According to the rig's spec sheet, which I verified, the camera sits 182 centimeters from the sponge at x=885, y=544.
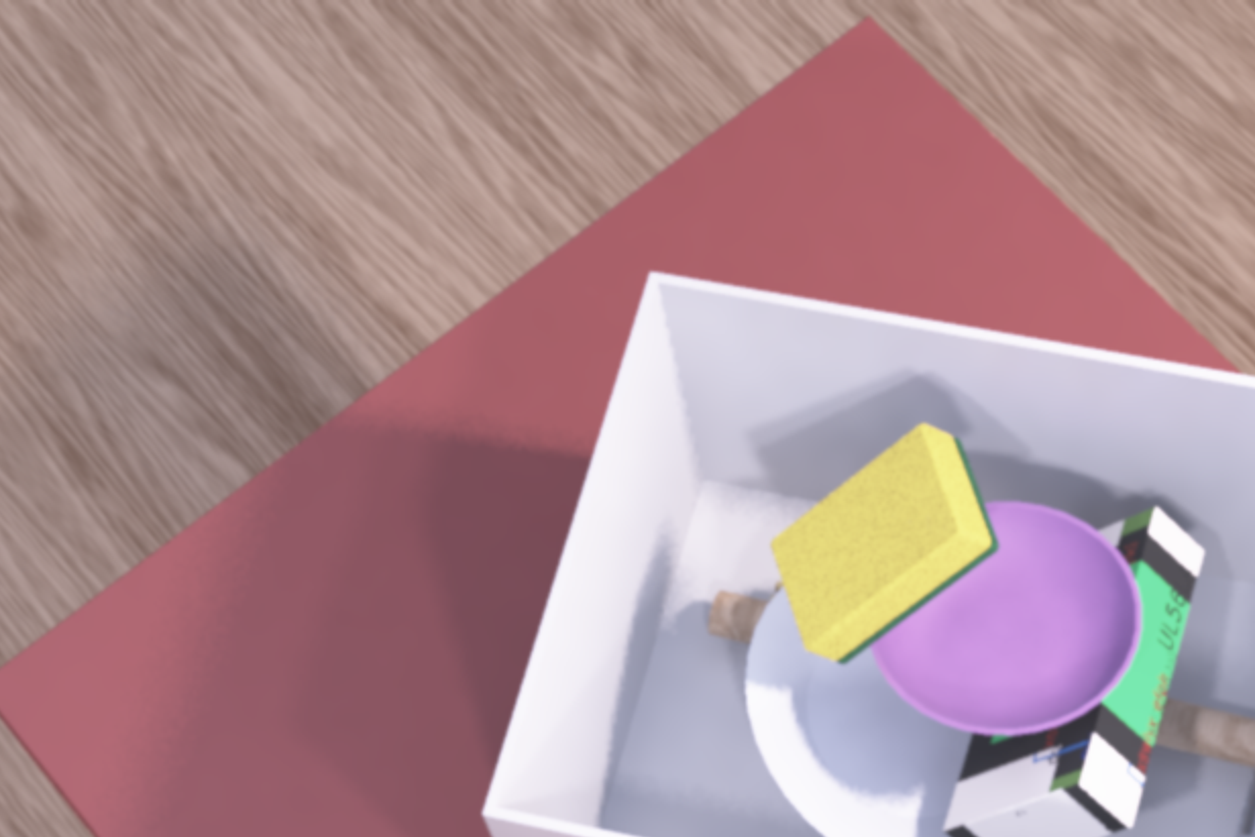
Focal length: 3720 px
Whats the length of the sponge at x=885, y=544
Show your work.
Depth = 182.0 cm (from the question)
Opposite edges: (793, 611), (972, 477)
Apparent span = √((972 - 793)² + (611 - 477)²) = 224 px
Physical span = depth · apparent span / focal length = 182.0 · 224 / 3720 = 11.0 cm
